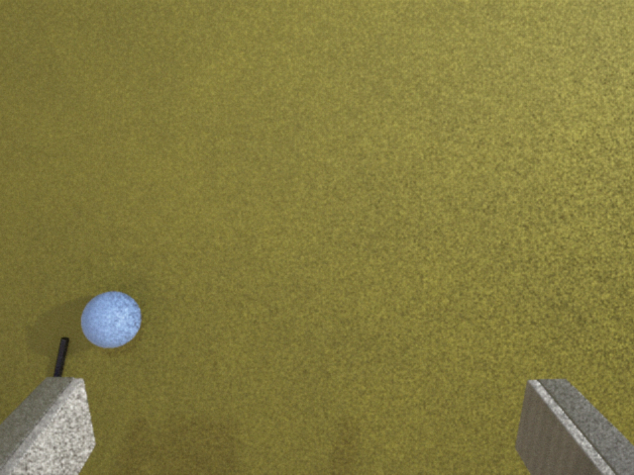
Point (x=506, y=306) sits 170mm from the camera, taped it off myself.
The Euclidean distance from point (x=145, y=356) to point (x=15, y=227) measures 64mm.
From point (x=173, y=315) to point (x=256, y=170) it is 61mm.
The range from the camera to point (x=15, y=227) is 145mm.
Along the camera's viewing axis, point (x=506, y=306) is 170mm out.
